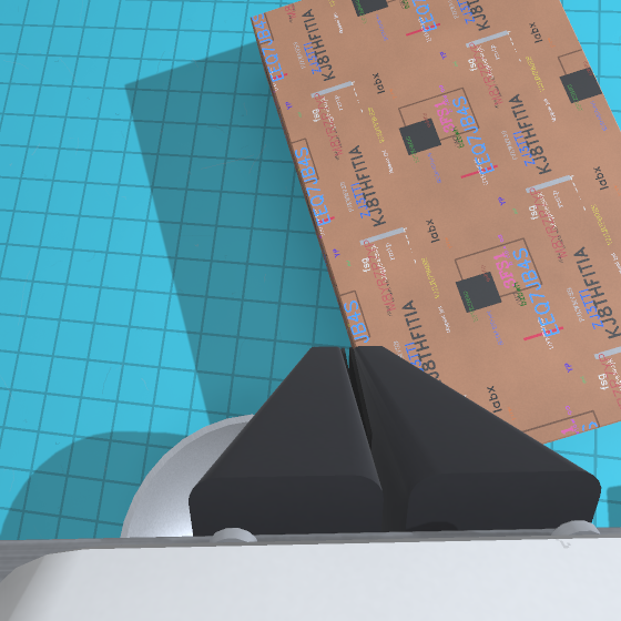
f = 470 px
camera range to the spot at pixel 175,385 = 0.27 m
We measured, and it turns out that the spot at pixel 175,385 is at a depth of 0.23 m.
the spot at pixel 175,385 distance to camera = 0.23 m
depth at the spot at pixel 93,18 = 0.27 m
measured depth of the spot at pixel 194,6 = 0.26 m
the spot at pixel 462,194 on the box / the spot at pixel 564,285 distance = 0.05 m
